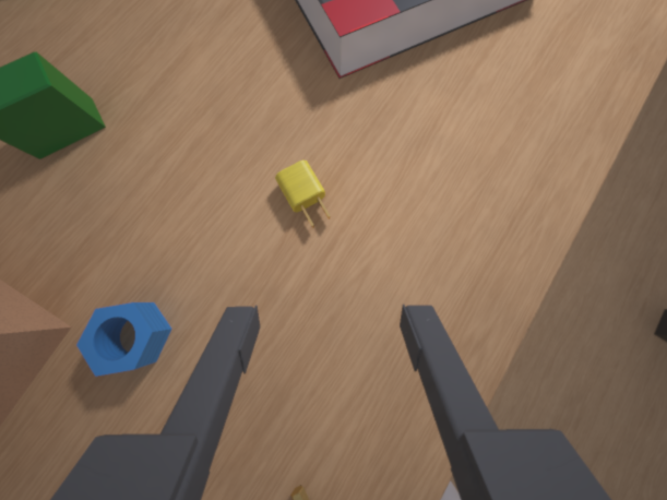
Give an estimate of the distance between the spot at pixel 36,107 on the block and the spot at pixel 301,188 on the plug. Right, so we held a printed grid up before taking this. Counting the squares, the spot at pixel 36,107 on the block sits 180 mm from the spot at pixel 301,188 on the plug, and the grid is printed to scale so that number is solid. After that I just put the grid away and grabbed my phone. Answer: I get 180 mm.
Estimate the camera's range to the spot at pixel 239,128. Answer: The depth is 212 mm.
